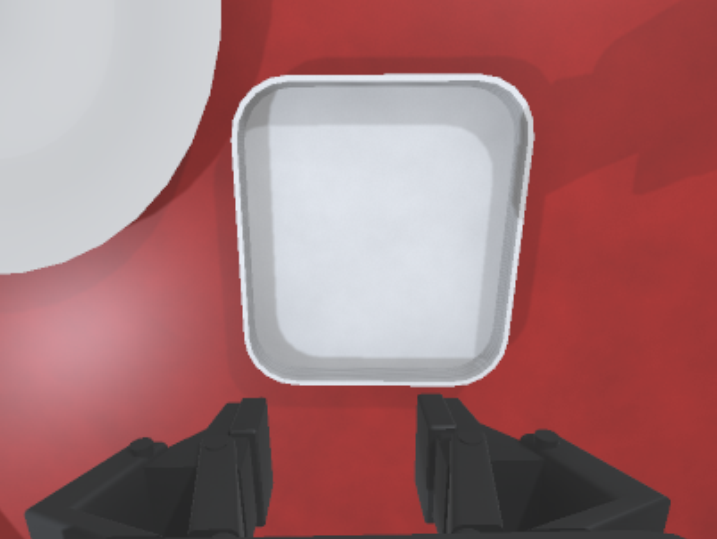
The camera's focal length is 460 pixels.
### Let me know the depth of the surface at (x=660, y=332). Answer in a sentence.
It's roughly 261 mm from the lens.

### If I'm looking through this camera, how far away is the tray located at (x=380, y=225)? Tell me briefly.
About 239 mm.

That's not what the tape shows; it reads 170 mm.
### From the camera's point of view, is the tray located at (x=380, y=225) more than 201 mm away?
no

